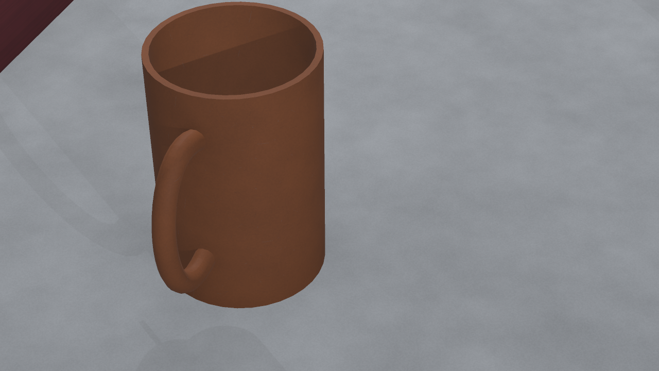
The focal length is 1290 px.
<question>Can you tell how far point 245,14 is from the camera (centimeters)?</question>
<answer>Around 57.3 cm.</answer>
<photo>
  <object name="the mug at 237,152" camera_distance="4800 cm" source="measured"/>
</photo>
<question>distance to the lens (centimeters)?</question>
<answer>Roughly 52.9 cm. The 4800 cm figure must have the wrong number or unit.</answer>
